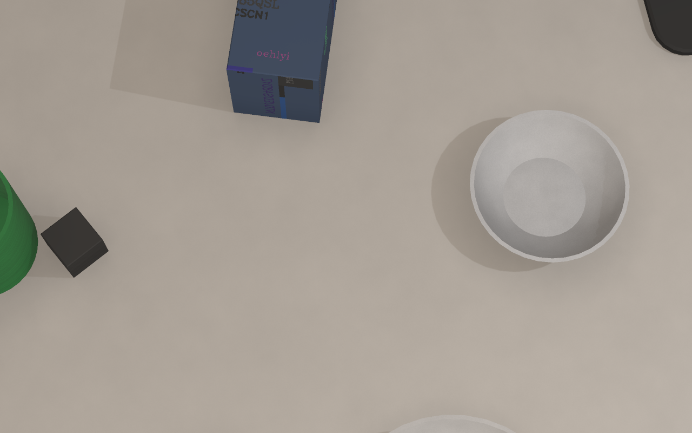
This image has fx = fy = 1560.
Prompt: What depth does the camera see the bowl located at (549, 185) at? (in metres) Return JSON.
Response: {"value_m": 1.154}

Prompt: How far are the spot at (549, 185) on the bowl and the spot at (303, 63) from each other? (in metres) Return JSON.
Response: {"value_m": 0.209}

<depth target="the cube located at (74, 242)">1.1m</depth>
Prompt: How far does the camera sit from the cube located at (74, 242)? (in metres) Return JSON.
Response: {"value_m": 1.1}

